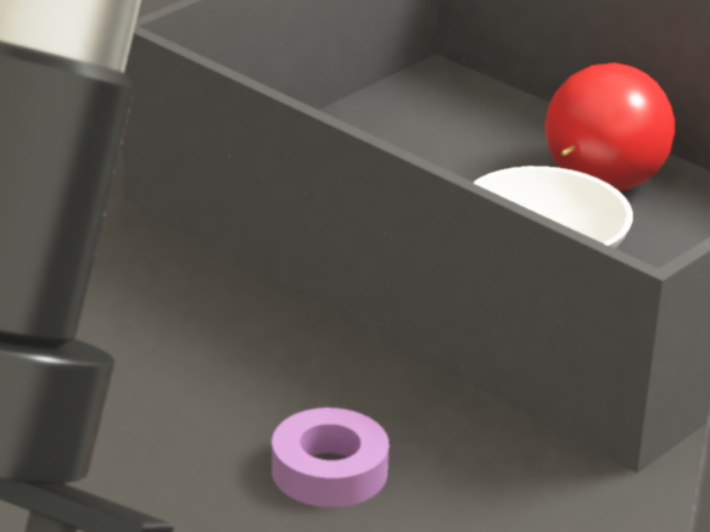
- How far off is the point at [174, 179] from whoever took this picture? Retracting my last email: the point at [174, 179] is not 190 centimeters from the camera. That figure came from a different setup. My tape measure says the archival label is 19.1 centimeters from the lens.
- around 132.8 centimeters
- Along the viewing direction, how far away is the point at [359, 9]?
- around 146.5 centimeters
